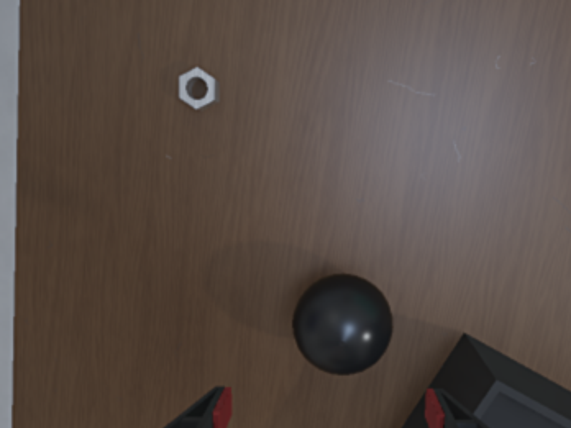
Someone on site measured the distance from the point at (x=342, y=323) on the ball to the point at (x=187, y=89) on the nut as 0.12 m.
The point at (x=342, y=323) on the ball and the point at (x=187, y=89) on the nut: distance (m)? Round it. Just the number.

0.12

